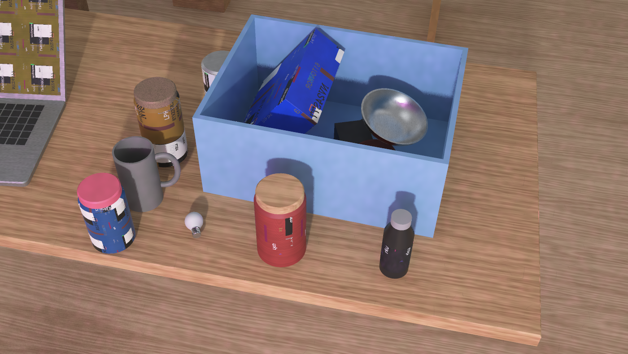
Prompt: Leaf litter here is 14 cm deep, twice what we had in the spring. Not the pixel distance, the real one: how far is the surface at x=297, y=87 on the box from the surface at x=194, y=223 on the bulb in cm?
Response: I'd say 27.7 cm.

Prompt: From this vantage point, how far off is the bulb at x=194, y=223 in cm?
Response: Close to 112.6 cm.

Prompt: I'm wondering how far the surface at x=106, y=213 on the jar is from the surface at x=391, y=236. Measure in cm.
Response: Estimated: 42.6 cm.

